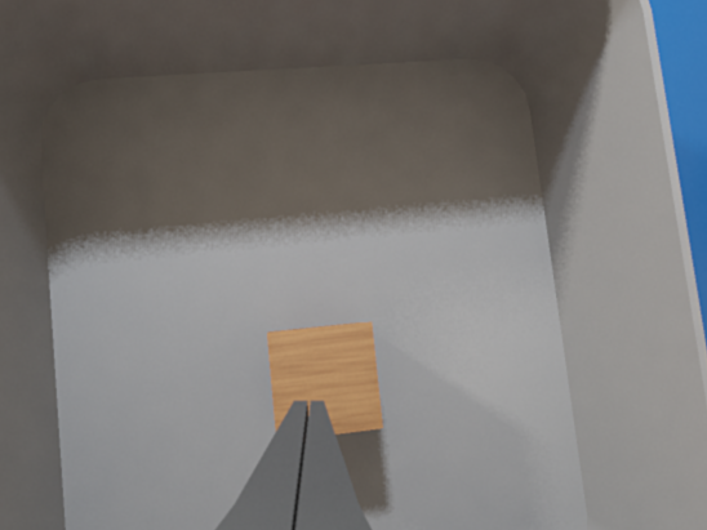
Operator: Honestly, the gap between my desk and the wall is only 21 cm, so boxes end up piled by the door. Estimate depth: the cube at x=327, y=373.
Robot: 17.9 cm
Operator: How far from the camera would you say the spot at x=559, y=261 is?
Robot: 22.1 cm
